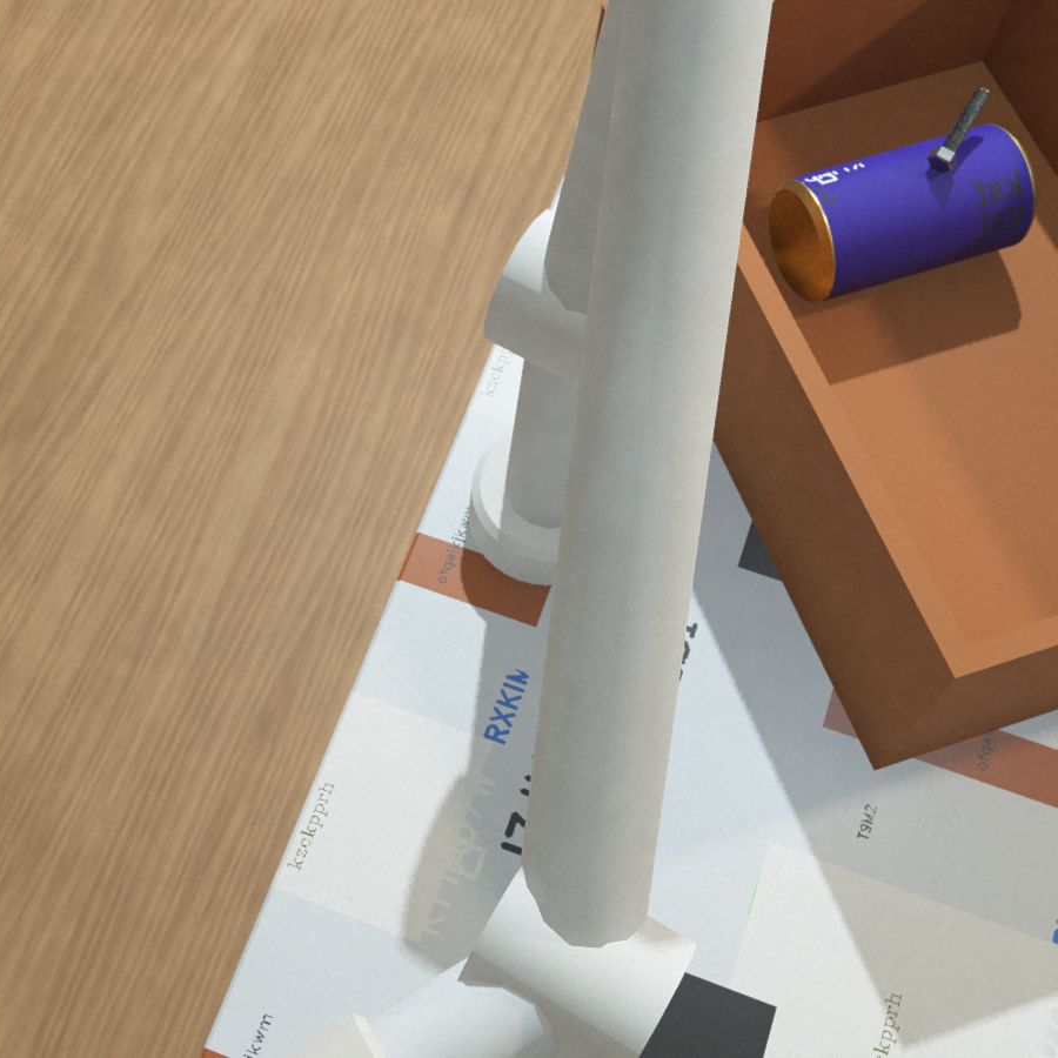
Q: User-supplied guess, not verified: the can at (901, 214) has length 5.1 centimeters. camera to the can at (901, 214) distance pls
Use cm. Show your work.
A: True span ≈ 13.4 cm
Edge pixels: (772, 249), (1033, 175)
Apparent span = √((1033 - 772)² + (249 - 175)²) = 271 px
Focal length ≈ 1650 px
Distance = focal length × true span / apparent span = 1650 × 13.4 / 271 = 81.6 cm
